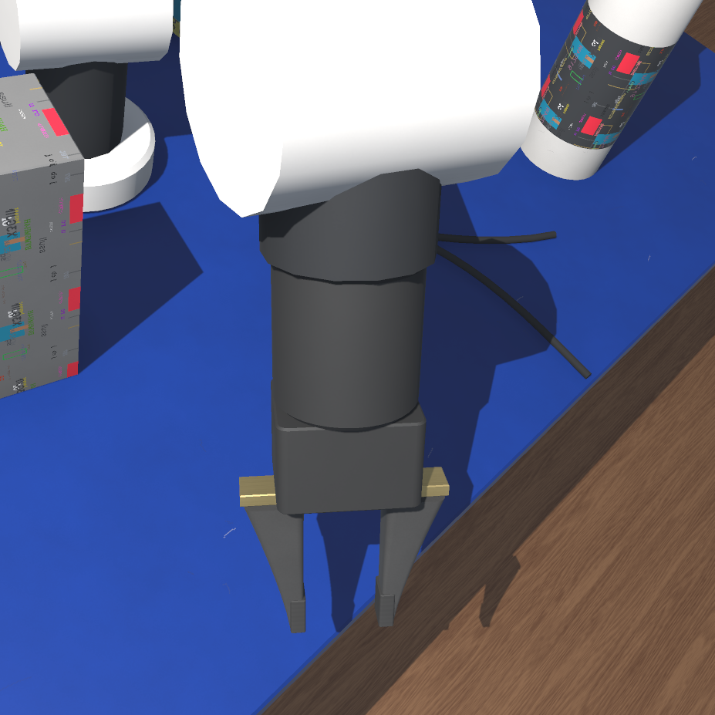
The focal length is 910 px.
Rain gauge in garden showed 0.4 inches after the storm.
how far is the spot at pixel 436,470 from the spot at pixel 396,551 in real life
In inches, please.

Approx. 1.7 inches

